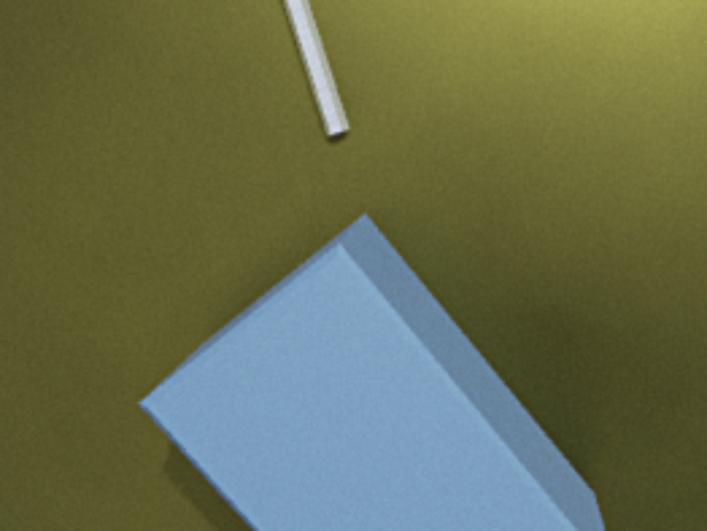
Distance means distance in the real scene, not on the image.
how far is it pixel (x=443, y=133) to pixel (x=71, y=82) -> 77 mm.
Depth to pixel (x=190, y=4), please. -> 236 mm.
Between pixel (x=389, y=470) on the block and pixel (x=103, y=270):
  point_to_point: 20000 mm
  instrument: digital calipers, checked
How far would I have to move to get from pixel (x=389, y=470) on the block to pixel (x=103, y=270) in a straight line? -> I think there's been a mix-up: it looks like 85 mm, not 20000 mm.
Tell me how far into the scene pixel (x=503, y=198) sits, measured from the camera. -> 235 mm.
